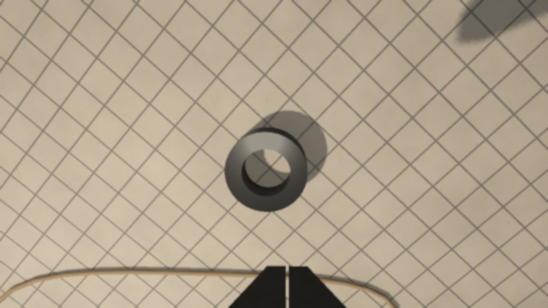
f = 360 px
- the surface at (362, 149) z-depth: 245 mm
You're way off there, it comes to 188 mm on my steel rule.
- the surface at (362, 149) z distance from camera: 188 mm
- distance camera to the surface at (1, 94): 193 mm
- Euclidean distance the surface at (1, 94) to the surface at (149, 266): 123 mm
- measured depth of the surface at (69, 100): 192 mm
